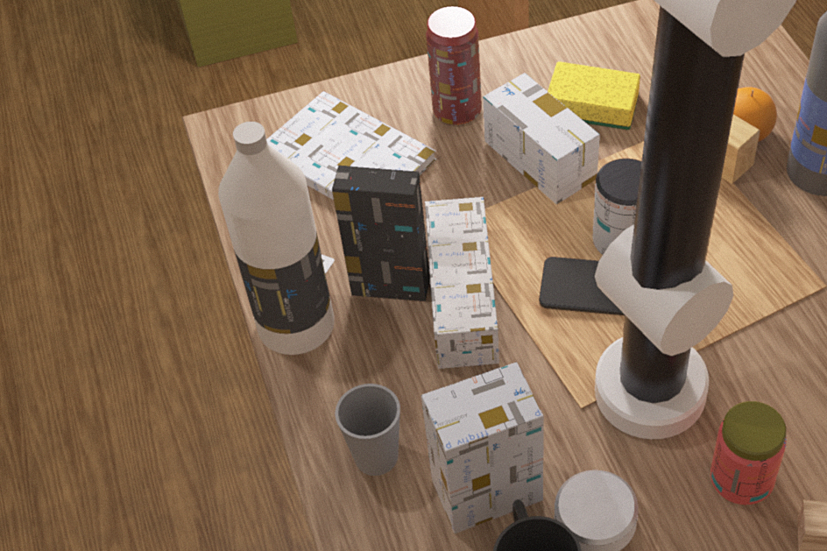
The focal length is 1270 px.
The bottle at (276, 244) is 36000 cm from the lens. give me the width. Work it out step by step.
36000 cm can't be right, so I'll go by the picture.
Depth: about 131.1 cm
Edges: (234, 249), (314, 226)
Span in the image = sqrt((314 - 234)^2 + (249 - 226)^2) = 83 px
Actual span = depth * span in the image / focal length = 131.1 * 83 / 1270 = 8.6 cm
